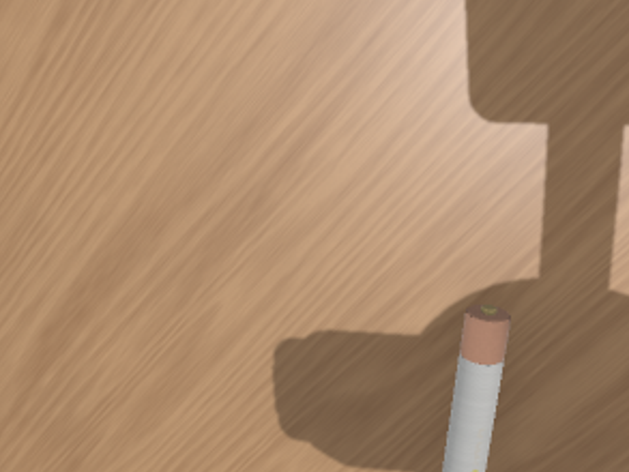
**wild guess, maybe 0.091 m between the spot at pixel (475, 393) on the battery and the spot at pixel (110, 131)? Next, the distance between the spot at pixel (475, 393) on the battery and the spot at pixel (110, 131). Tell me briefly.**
Close to 0.105 m.

